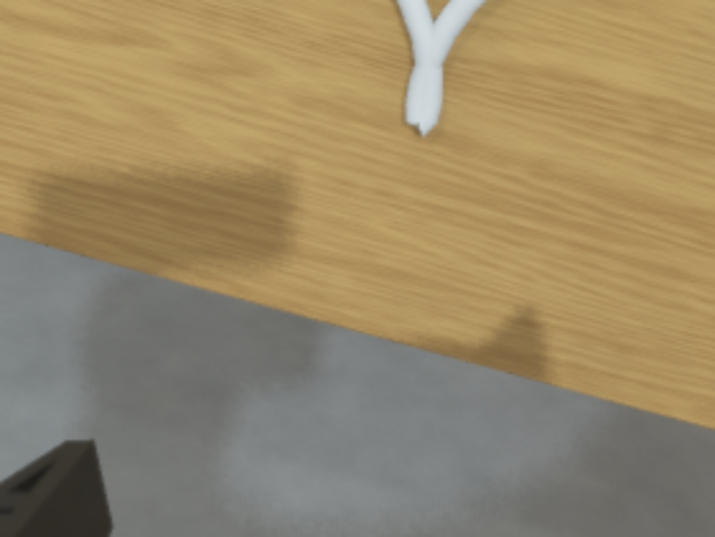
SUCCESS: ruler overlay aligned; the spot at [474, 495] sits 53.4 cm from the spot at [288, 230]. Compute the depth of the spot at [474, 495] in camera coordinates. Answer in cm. around 76.7 cm
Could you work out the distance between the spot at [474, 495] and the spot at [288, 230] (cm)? 53.4 cm
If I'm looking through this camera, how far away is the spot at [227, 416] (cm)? around 79.1 cm
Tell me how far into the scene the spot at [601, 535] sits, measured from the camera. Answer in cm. around 75.5 cm
